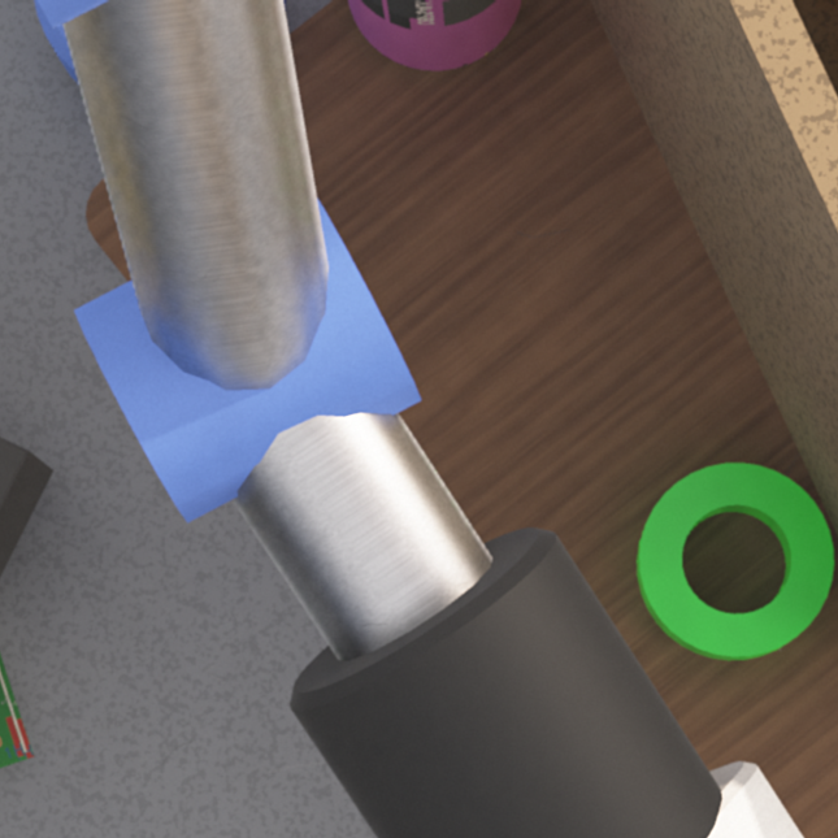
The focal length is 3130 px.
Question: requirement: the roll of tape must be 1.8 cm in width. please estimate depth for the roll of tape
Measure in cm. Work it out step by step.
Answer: Real span: about 5.8 cm
Endpoints: (664, 631), (804, 491)
Apparent span = sqrt((804 - 664)^2 + (631 - 491)^2) = 198 px
Depth = focal length * real span / apparent span = 3130 * 5.8 / 198 = 91.7 cm
